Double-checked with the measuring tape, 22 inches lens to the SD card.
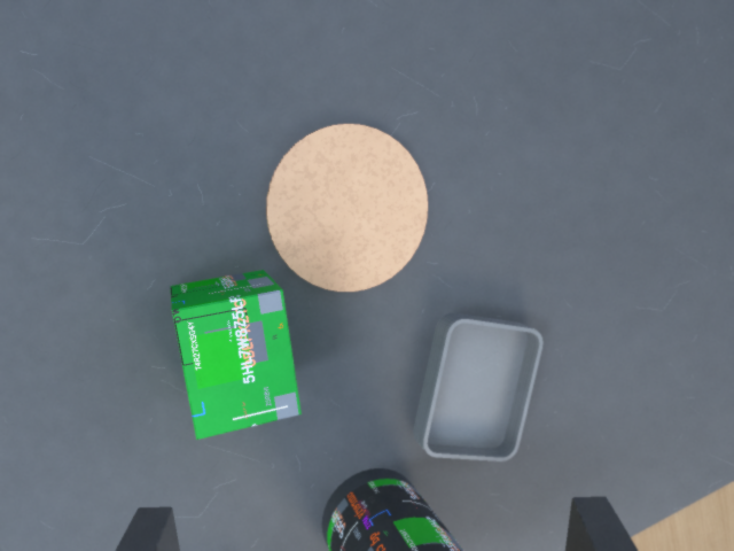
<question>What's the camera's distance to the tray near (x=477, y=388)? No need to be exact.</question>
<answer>approximately 17 inches</answer>
